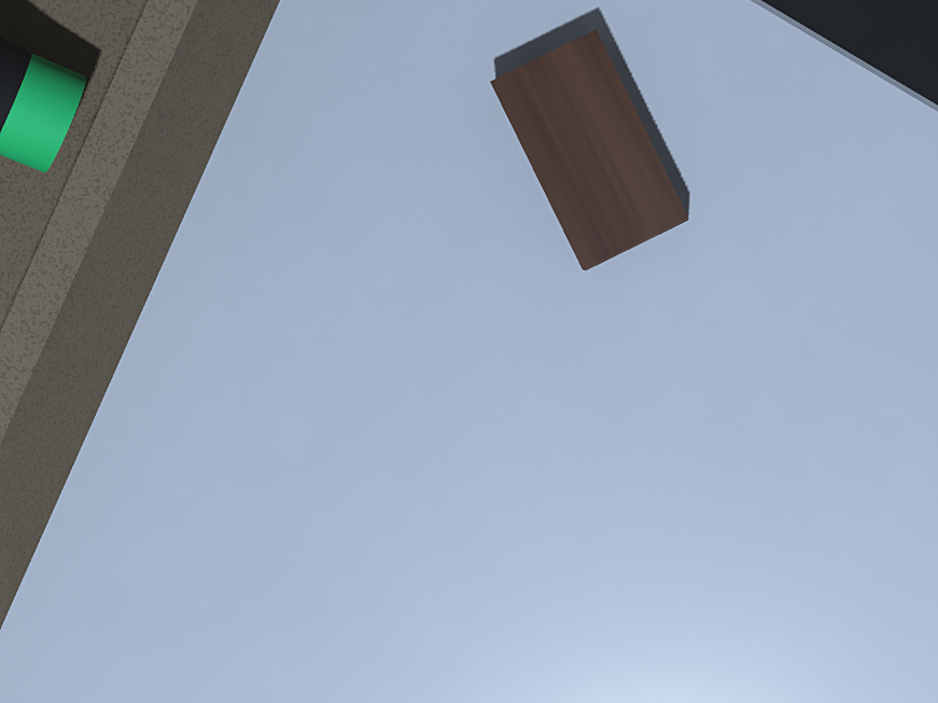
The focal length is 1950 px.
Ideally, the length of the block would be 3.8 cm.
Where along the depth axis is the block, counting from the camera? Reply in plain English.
The distance between the lens and the block is 56 cm.
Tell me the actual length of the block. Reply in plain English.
The longest visible dimension of the block is 6.1 cm.
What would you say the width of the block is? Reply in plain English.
The block has a width of 3.3 cm.
